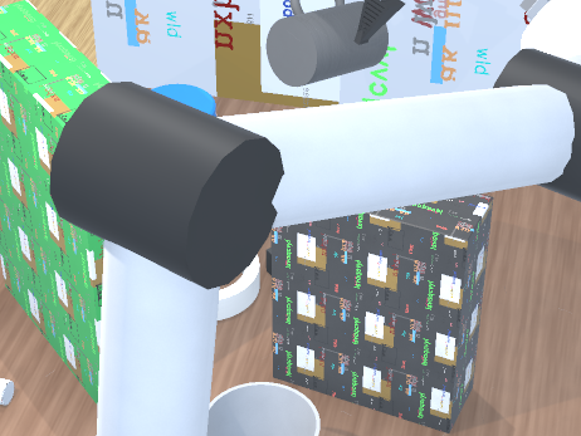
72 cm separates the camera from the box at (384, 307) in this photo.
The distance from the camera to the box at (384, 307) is 72 cm.
